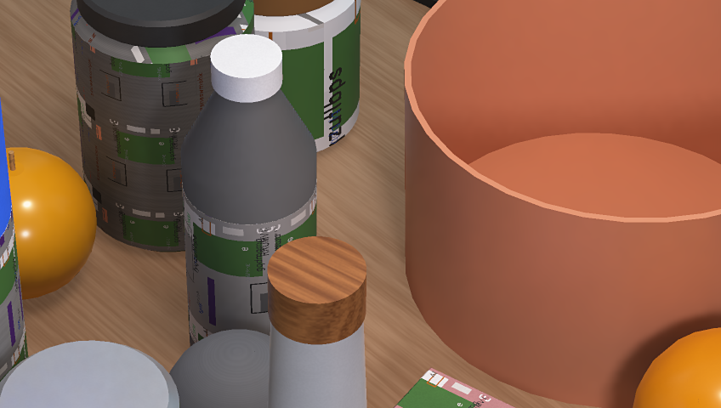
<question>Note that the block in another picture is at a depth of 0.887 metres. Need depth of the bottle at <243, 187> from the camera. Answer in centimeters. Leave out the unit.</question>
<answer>105.6</answer>
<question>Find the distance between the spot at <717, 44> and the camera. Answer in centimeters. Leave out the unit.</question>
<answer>121.3</answer>
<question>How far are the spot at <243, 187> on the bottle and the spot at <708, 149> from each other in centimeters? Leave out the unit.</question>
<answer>29.9</answer>
